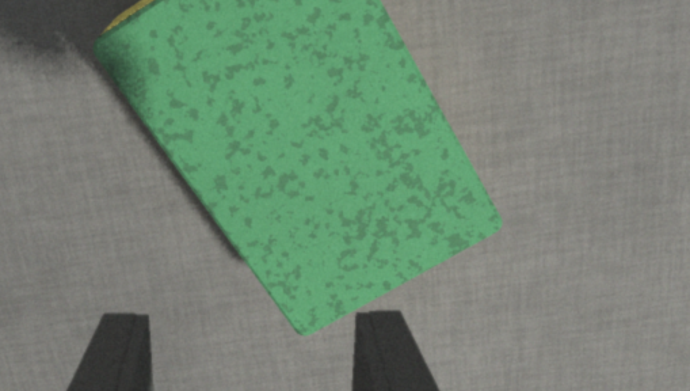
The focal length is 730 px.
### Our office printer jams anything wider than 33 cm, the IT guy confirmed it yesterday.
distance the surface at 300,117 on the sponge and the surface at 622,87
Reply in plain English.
Just about 10.6 cm.

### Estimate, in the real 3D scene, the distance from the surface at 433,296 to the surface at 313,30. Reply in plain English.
Estimated: 11.1 cm.

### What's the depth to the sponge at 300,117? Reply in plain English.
Estimated at 18 cm.

